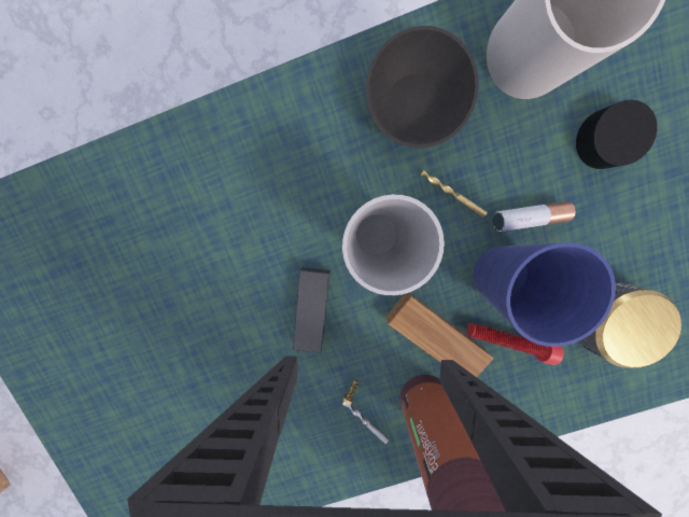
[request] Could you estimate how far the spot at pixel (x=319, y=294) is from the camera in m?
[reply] 0.282 m
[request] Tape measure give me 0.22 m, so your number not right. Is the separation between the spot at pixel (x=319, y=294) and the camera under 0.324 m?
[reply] Yes
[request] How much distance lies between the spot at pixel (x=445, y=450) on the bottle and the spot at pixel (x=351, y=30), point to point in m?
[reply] 0.849 m
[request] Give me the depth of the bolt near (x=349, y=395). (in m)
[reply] 0.244 m
